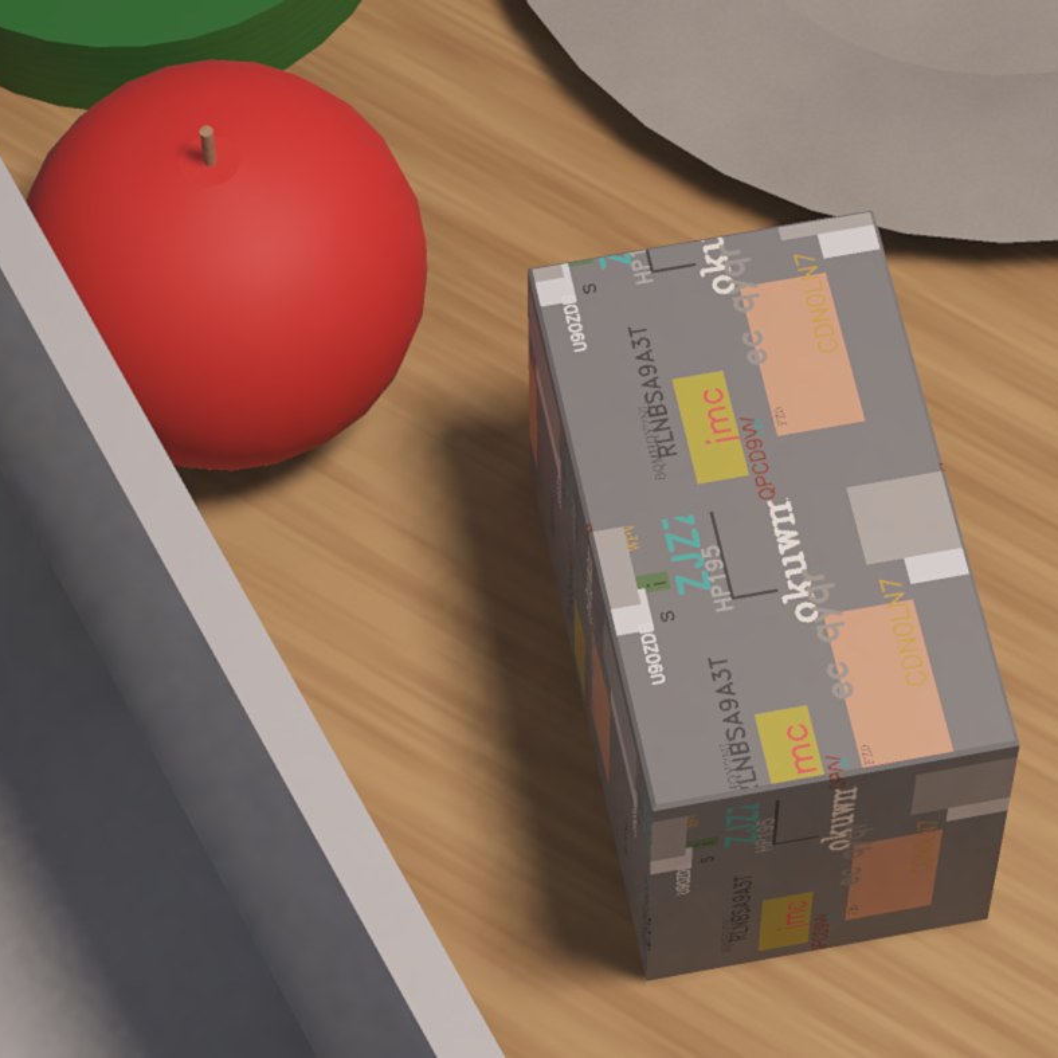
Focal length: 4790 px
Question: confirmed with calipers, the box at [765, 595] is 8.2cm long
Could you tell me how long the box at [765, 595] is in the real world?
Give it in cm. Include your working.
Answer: Real size ~ 8.2 cm (from the question)
So the length is 8.2 cm.
